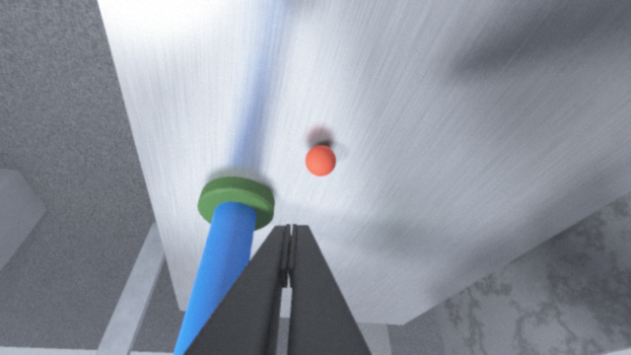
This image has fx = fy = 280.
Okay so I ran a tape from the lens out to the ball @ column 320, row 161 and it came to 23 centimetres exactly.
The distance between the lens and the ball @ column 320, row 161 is 23 centimetres.
